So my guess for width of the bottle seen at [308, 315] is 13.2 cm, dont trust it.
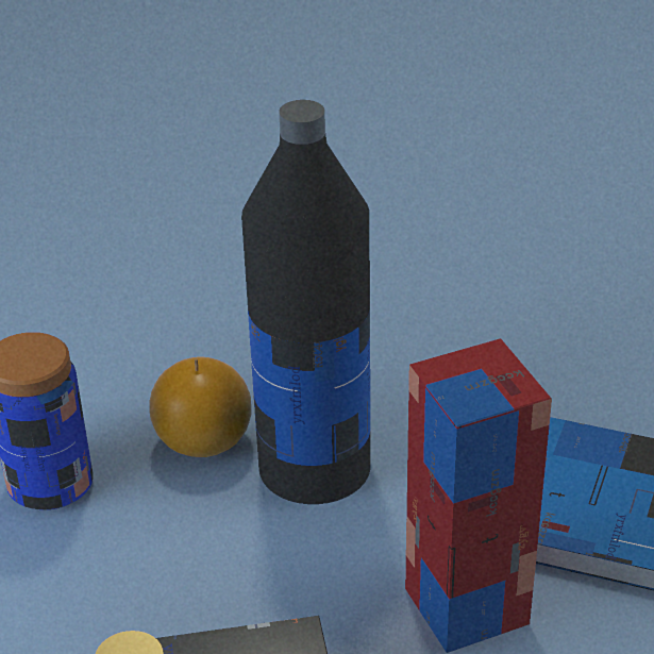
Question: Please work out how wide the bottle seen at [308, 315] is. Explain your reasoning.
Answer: Depth: about 108.8 cm
Edges: (248, 302), (369, 302)
Size in the image = 369 - 248 = 121 px
Focal length: about 1550 px
True size = depth * size in the image / focal length = 108.8 * 121 / 1550 = 8.5 cm
